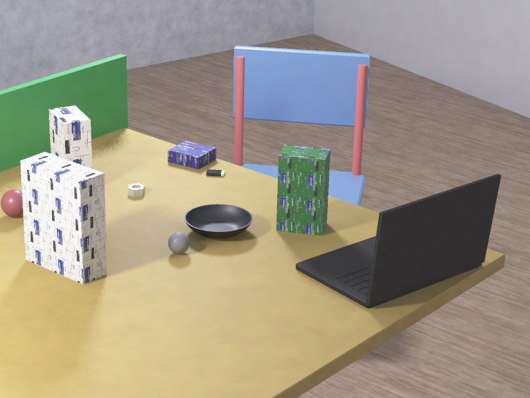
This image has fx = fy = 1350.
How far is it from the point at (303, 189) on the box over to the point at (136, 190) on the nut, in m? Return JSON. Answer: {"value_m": 0.39}
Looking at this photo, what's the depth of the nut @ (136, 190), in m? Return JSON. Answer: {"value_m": 2.86}
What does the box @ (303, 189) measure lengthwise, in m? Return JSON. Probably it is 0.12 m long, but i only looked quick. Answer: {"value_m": 0.17}
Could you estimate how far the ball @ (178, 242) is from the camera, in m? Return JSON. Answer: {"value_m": 2.59}
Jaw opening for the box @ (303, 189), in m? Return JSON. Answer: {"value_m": 0.1}
